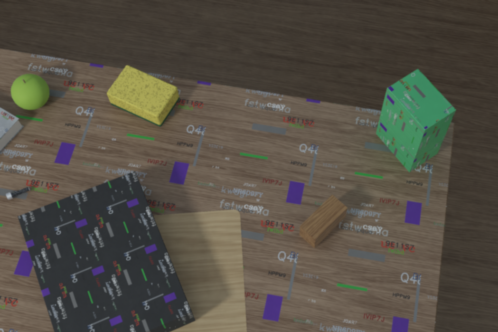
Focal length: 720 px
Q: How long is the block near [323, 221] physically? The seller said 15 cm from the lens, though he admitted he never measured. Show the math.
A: Depth ~ 120.1 cm
Endpoints: (304, 239), (341, 202)
Size in the image = sqrt((341 - 304)**2 + (239 - 202)**2) = 52 px
Real size = depth * size in the image / focal length = 120.1 * 52 / 720 = 8.7 cm
